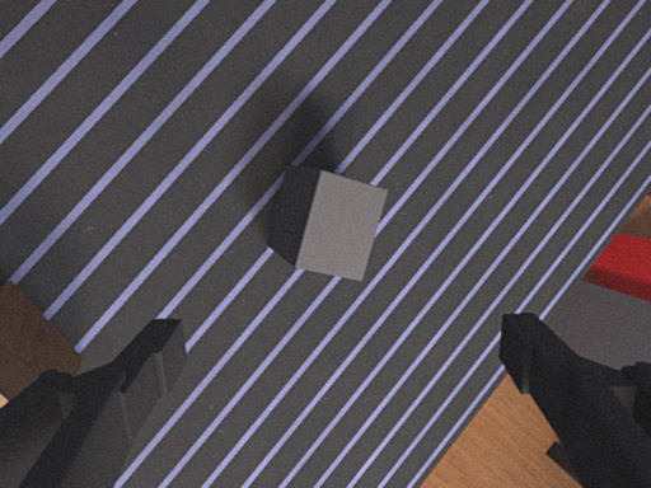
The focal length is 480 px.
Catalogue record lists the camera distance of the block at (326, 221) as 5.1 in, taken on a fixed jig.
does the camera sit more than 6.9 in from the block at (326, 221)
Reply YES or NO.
NO
